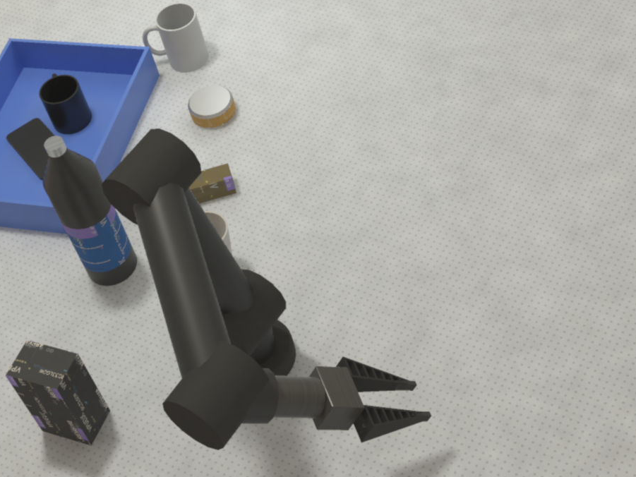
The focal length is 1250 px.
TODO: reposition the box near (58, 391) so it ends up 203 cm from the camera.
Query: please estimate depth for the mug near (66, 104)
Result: 229 cm
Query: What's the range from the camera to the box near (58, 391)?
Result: 180 cm
